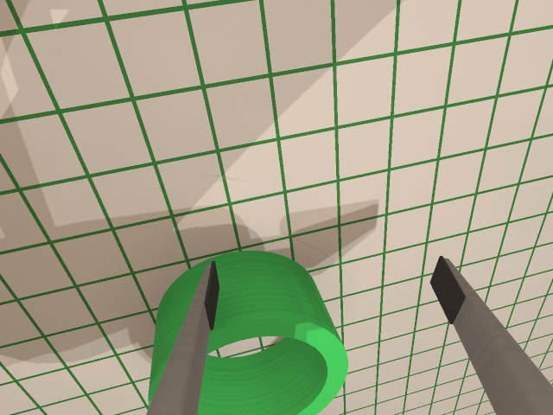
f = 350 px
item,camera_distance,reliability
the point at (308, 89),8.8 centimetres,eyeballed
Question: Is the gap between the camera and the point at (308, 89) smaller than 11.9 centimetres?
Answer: No

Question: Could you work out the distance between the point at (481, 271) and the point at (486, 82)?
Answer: About 13.3 centimetres

